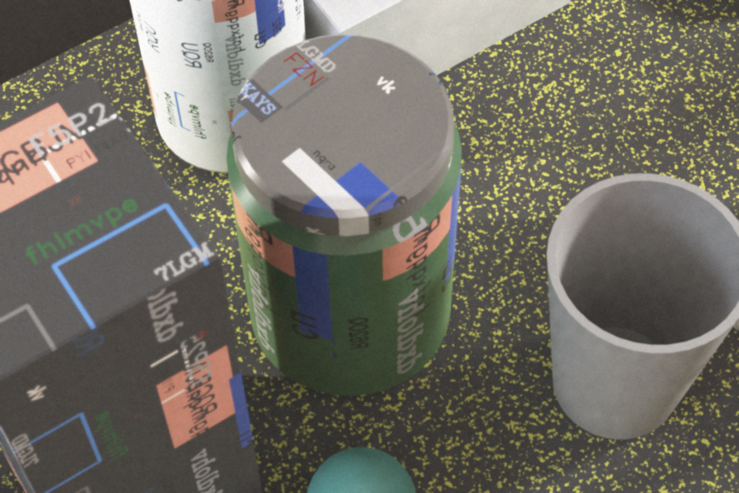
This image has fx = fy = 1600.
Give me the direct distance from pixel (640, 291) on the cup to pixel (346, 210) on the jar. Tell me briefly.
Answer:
Looks like 153mm.
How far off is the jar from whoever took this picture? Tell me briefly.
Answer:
Estimated at 505mm.
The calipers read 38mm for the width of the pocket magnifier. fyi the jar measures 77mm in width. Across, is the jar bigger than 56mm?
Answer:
Yes
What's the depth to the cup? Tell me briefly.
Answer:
It's 605mm away.
